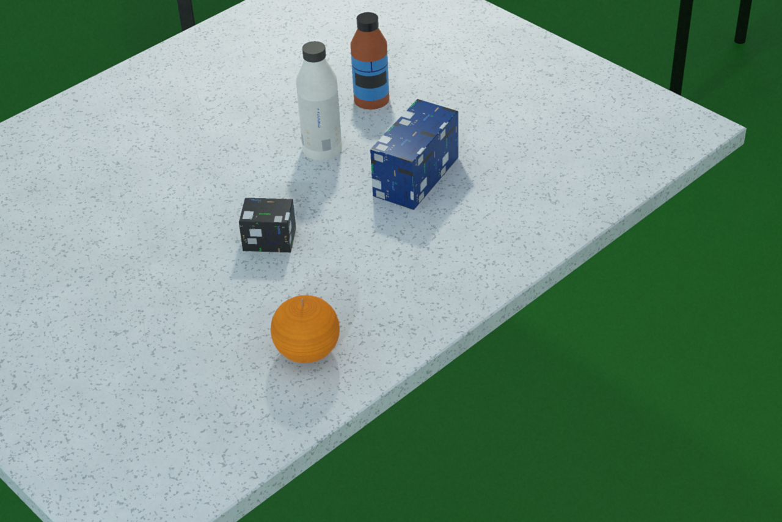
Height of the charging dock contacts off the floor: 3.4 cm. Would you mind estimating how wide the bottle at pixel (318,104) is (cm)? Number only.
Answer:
5
